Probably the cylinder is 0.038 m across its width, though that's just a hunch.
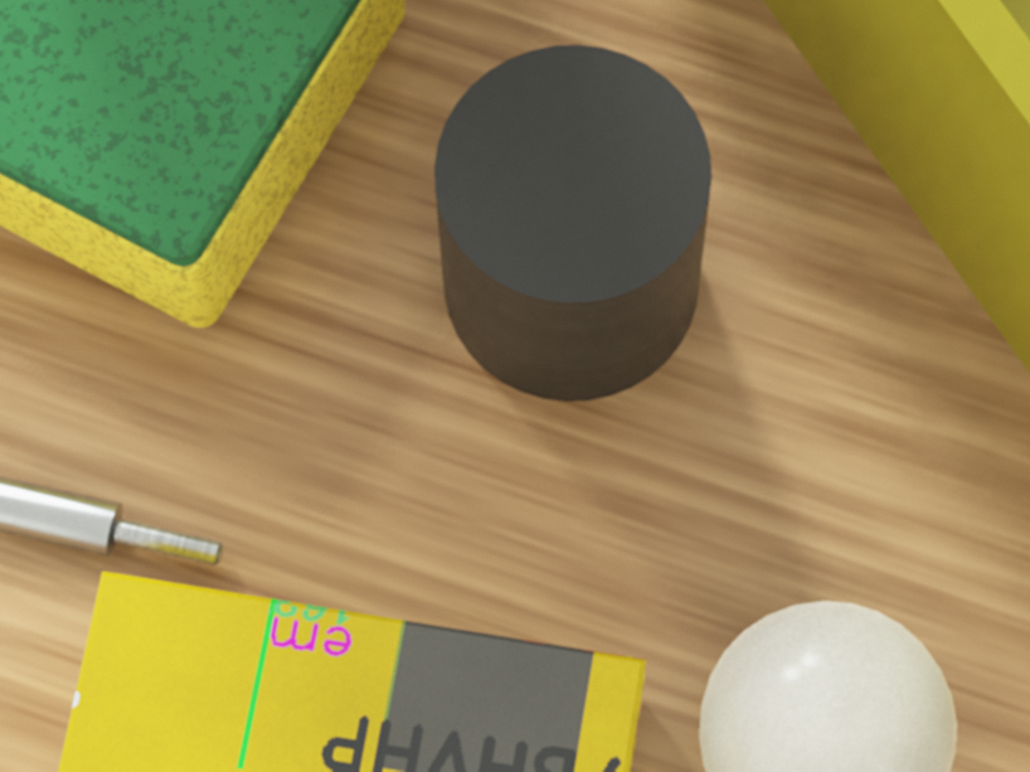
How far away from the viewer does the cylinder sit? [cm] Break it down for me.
Real size ≈ 4.1 cm
Edges: (438, 222), (705, 222)
Size in the image = 705 - 438 = 267 px
Focal length ≈ 3500 px
Distance from the camera = focal length * real size / size in the image = 3500 * 4.1 / 267 = 53.7 cm
